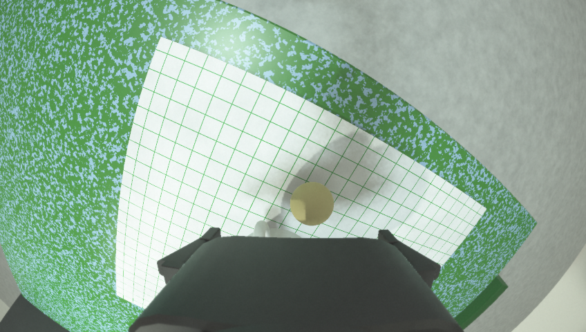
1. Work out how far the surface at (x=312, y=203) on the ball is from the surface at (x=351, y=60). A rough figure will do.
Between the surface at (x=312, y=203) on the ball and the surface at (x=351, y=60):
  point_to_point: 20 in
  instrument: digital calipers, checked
Straight line: 20 in.
